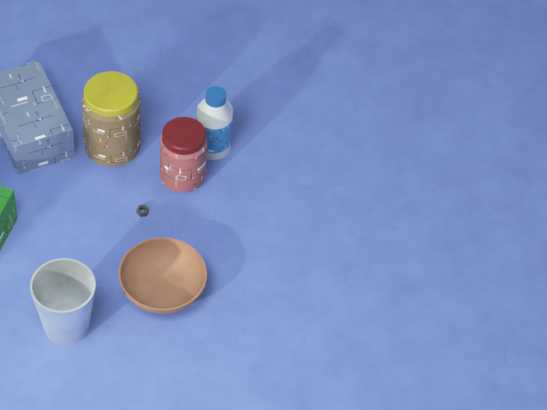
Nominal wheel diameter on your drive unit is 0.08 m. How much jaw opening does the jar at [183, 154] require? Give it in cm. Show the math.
Depth ≈ 185.4 cm
Edges: (160, 154), (206, 154)
Apparent span = 206 - 160 = 46 px
Focal length ≈ 1310 px
Actual span = depth · apparent span / focal length = 185.4 · 46 / 1310 = 6.5 cm
